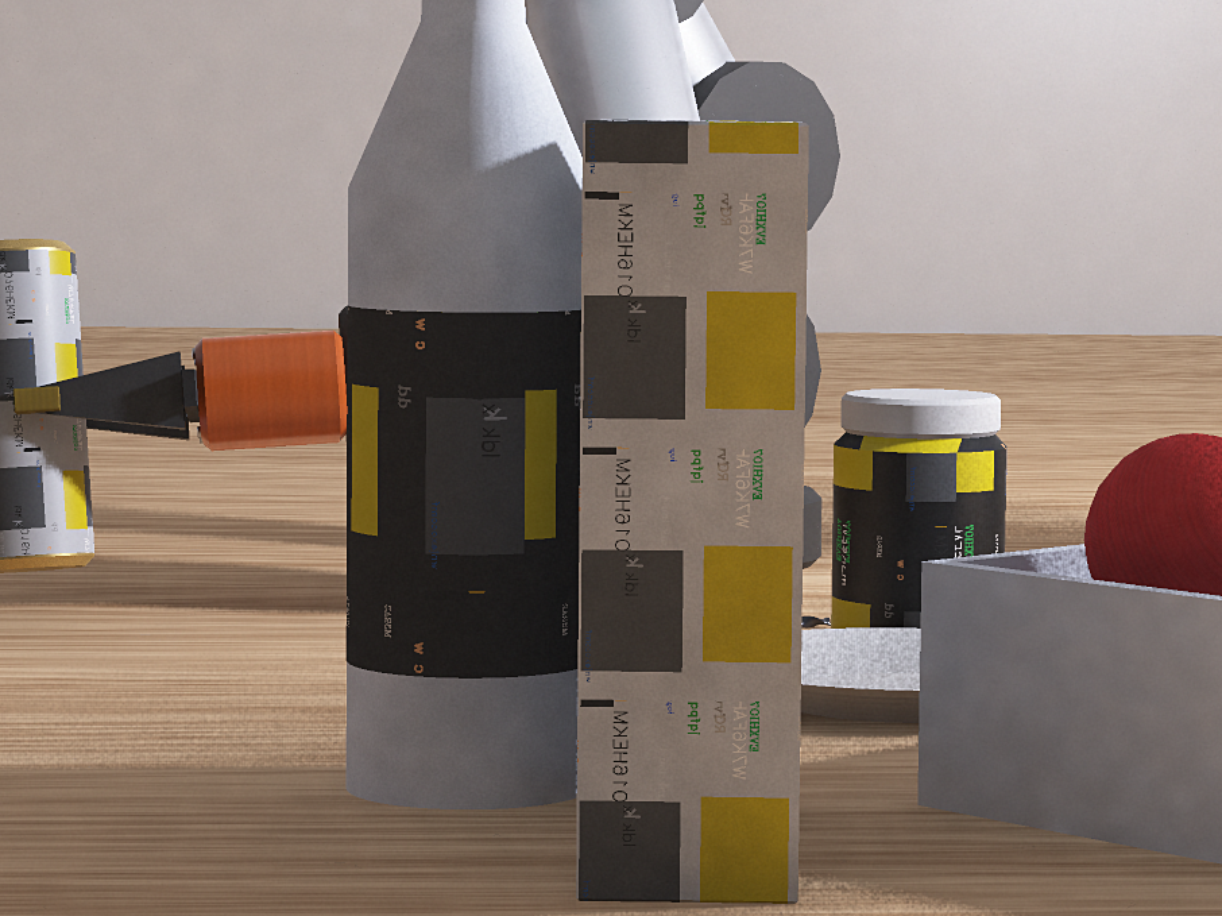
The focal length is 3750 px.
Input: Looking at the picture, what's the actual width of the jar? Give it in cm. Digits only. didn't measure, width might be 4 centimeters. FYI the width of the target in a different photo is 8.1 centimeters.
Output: 6.7
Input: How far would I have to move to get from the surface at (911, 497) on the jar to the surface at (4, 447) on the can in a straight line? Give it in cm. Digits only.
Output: 37.2
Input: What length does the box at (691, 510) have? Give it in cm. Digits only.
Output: 20.8
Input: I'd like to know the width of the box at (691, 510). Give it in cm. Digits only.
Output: 5.9
